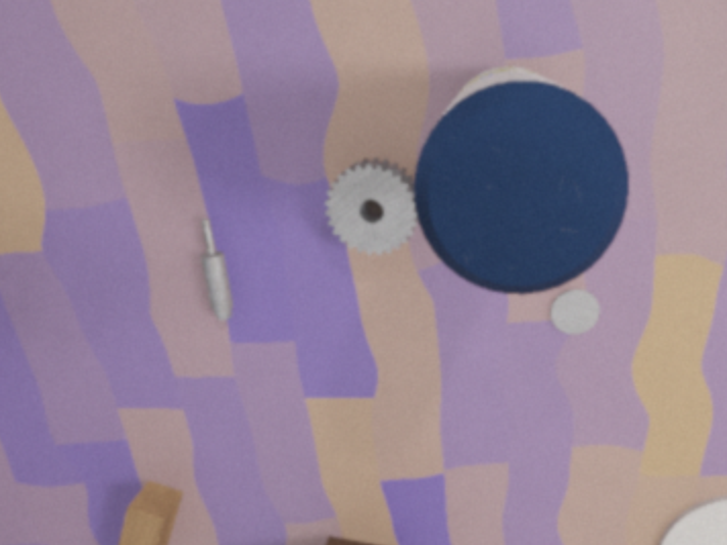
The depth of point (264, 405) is 0.34 metres.
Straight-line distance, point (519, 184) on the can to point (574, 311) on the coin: 0.17 metres.
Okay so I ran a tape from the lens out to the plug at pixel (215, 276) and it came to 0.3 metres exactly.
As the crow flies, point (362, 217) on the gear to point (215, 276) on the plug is 0.08 metres.
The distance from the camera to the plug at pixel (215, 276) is 0.3 metres.
